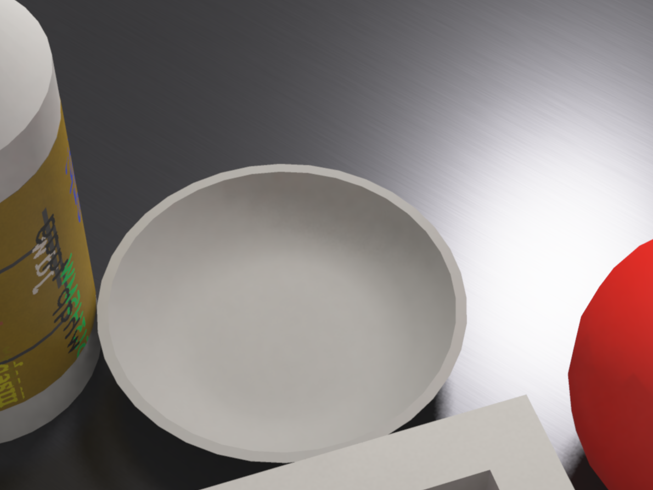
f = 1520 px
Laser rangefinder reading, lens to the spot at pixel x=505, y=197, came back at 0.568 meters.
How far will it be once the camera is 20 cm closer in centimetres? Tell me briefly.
It works out to 36.8 cm.
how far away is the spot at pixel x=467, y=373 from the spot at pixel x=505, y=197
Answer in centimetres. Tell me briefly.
Straight line: 8.1 cm.
